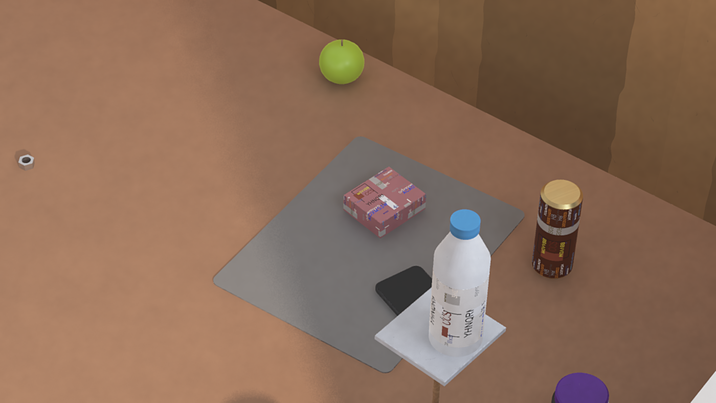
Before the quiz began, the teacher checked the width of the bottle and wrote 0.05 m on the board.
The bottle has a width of 0.05 m.
